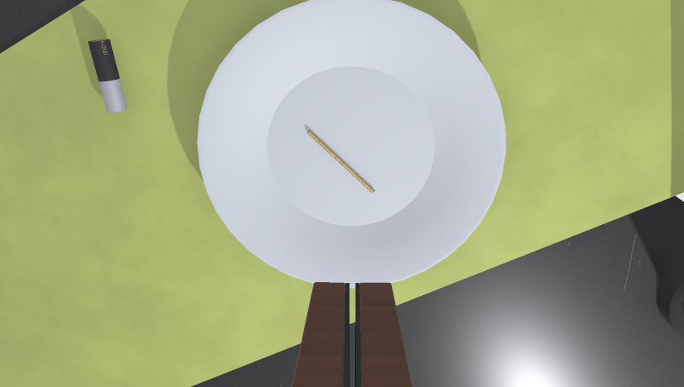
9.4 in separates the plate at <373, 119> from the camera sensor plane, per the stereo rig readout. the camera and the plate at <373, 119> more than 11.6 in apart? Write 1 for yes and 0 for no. 0
